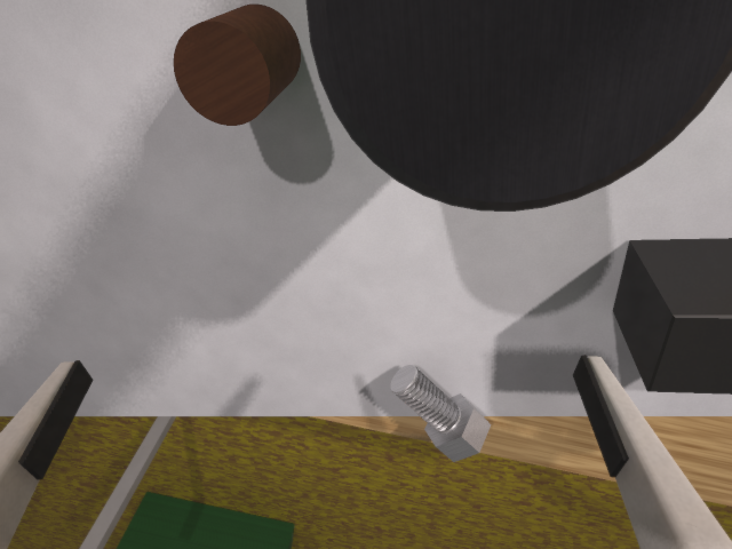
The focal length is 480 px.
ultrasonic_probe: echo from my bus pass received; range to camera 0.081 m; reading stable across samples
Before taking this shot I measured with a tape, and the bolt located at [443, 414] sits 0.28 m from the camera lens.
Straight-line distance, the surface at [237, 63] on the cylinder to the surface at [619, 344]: 0.233 m.
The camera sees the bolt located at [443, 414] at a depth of 0.28 m.
